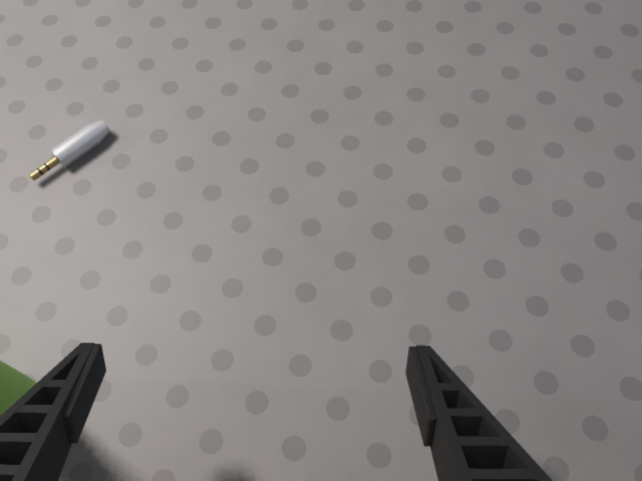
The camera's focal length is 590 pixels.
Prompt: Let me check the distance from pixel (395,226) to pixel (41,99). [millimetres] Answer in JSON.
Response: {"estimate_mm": 179}

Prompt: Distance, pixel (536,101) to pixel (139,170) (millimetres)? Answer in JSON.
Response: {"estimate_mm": 180}

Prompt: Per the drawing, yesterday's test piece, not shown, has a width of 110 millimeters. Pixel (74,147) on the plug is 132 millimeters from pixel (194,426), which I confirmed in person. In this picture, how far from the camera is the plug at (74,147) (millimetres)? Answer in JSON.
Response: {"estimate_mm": 253}

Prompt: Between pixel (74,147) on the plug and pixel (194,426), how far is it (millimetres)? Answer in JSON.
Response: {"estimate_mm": 132}

